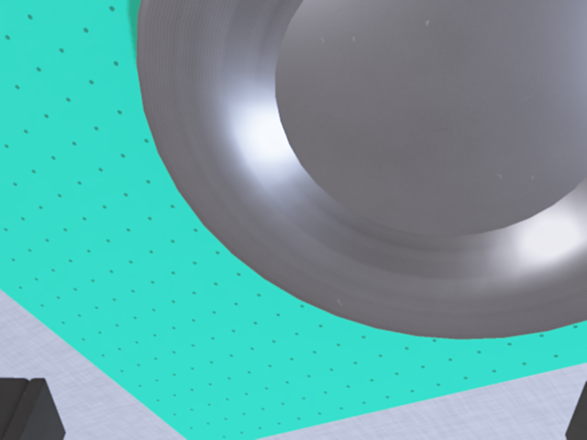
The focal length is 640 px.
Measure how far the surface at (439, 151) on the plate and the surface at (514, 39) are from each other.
44 mm

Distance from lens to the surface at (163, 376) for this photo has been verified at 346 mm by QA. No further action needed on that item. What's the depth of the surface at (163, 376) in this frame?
346 mm

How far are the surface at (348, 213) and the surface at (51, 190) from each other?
128 mm

